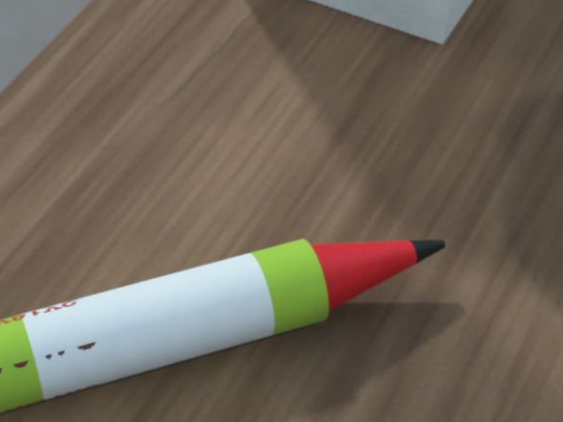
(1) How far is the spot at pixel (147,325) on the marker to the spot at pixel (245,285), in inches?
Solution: 0.7 inches
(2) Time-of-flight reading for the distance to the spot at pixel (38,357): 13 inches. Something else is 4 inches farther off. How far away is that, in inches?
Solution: 17 inches
